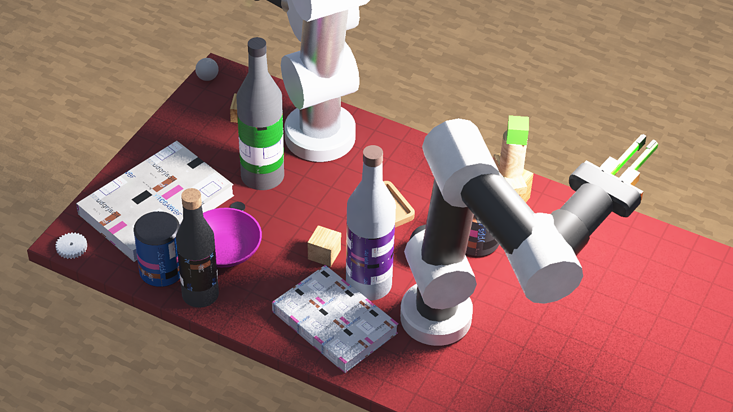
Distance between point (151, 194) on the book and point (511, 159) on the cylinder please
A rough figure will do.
Around 0.6 m.
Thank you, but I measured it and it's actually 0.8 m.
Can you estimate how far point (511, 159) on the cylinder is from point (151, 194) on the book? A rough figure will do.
No need to estimate: it's 0.8 m.
